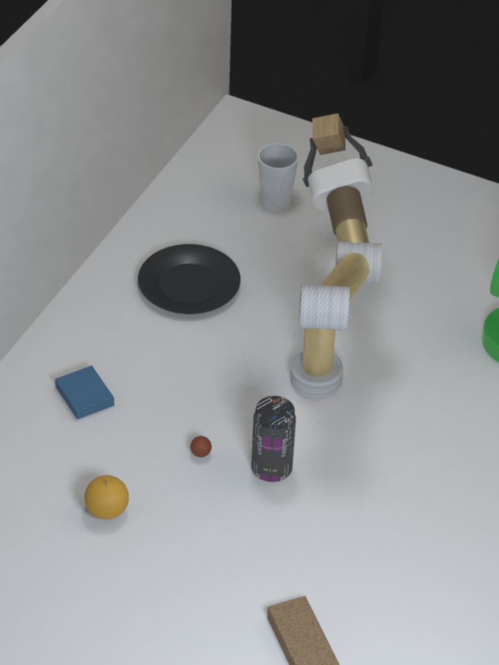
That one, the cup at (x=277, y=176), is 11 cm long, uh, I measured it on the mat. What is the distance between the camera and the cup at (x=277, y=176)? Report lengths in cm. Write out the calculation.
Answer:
Physical span ≈ 11.0 cm (as stated)
Edge pixels: (278, 143), (278, 213)
Apparent span = 213 - 143 = 70 px
Focal length ≈ 1800 px
Depth = focal length × physical span / apparent span = 1800 × 11.0 / 70 = 282.9 cm
